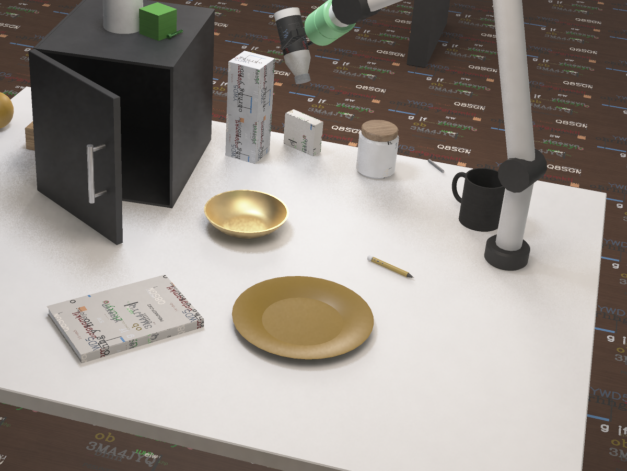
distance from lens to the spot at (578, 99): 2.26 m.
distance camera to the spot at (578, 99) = 2.26 m
